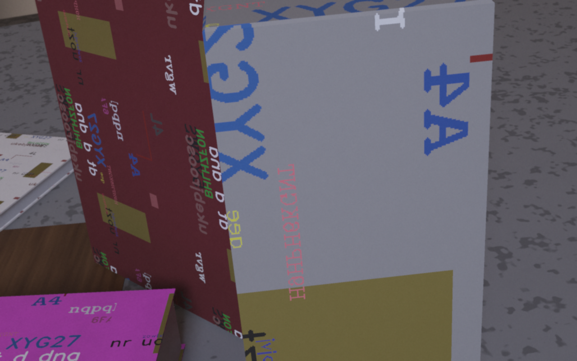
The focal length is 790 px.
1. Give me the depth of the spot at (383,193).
20.5 cm
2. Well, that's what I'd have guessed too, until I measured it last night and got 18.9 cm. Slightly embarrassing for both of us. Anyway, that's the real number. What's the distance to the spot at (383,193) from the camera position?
18.9 cm
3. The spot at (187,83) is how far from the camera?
31.1 cm
